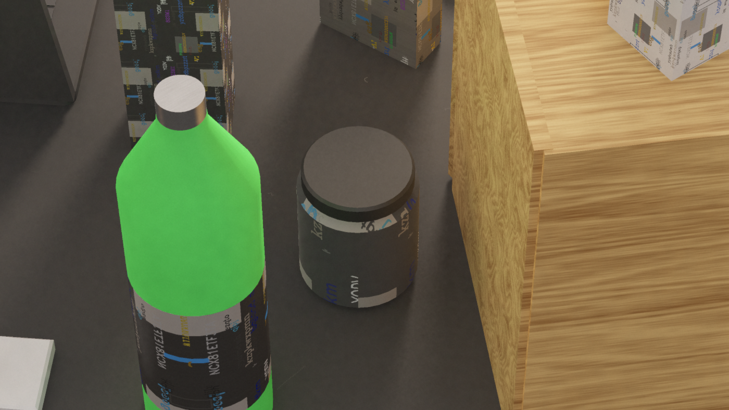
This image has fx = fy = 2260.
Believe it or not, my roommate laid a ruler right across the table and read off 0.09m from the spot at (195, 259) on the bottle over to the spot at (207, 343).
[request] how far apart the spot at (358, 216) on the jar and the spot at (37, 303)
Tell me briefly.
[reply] It comes to 0.27m.
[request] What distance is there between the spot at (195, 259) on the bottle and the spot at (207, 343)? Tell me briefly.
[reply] According to the information above, 0.09m.
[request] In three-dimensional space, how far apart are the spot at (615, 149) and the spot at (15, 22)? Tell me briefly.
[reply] 0.54m
